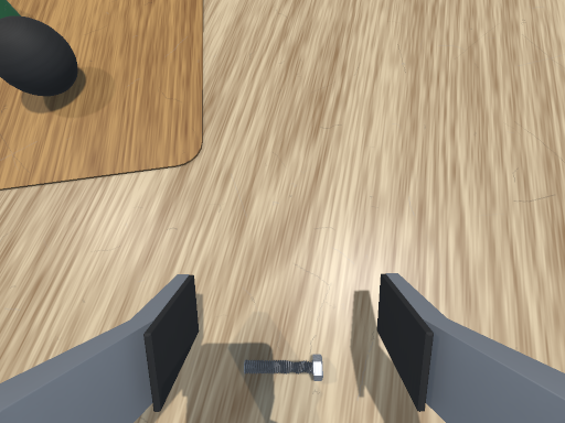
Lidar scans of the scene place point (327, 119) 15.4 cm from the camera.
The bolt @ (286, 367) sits 10.5 cm from the camera.
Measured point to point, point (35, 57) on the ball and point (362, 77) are 17.6 cm apart.
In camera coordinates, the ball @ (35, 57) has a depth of 14.6 cm.
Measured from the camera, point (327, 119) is 15.4 cm away.
